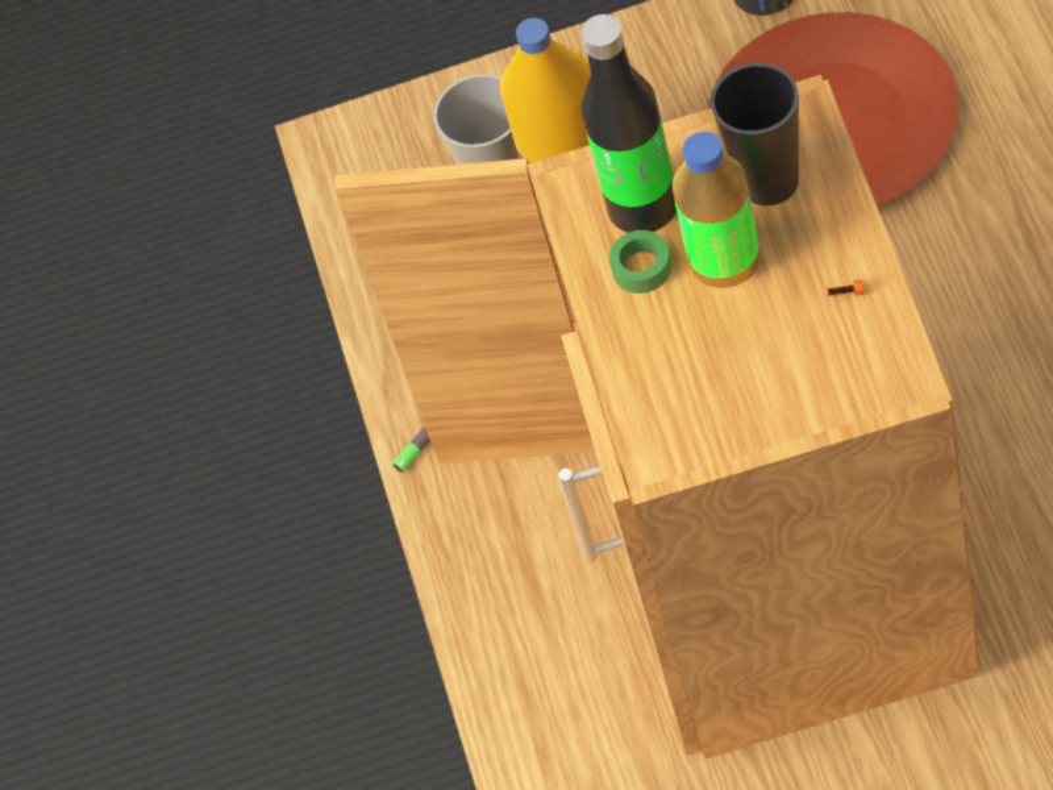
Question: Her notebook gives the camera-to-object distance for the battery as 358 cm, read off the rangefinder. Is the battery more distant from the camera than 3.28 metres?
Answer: yep

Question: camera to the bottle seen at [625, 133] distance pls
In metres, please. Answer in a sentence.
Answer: The camera sees the bottle seen at [625, 133] at a depth of 2.89 metres.

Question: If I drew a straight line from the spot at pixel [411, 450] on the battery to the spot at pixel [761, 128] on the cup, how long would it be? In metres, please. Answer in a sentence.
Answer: Going straight from the spot at pixel [411, 450] on the battery to the spot at pixel [761, 128] on the cup covers 0.74 metres.

